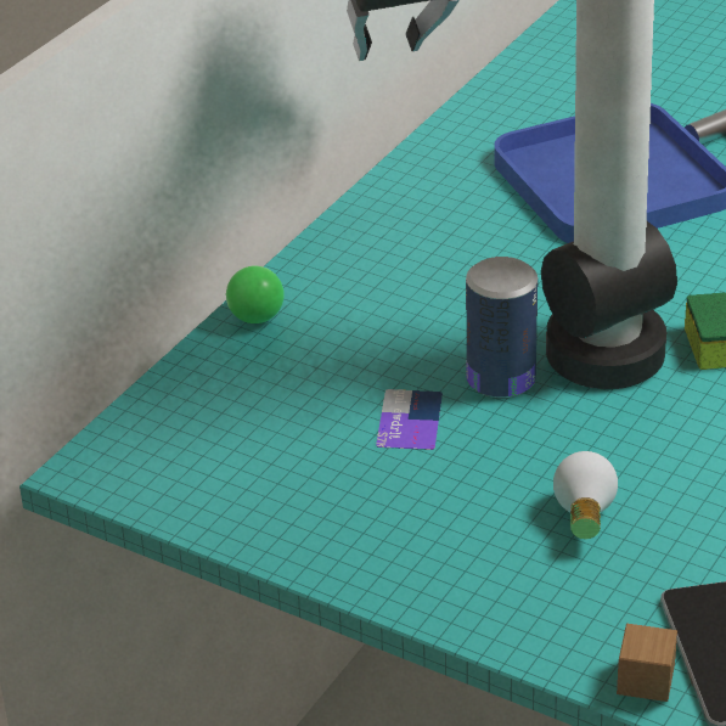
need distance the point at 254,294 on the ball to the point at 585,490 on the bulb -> 0.42 meters
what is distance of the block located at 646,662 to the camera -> 1.66 meters
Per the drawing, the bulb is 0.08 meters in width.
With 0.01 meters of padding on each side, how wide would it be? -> 0.1 meters
